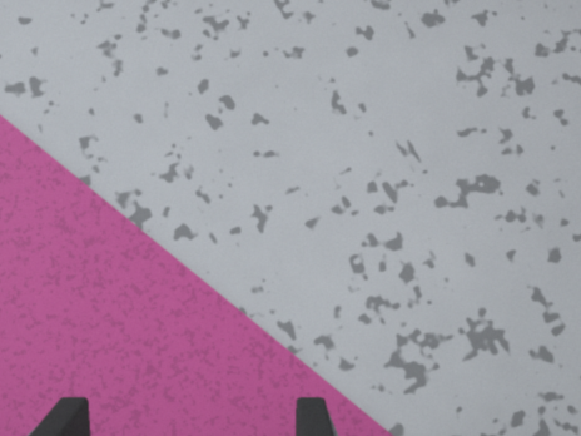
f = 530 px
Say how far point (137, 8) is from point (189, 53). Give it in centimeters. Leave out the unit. 3
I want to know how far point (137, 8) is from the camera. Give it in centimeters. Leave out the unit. 24
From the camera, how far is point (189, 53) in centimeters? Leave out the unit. 24
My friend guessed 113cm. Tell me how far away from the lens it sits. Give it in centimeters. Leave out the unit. 24
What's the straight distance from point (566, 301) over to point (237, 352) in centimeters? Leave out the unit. 14
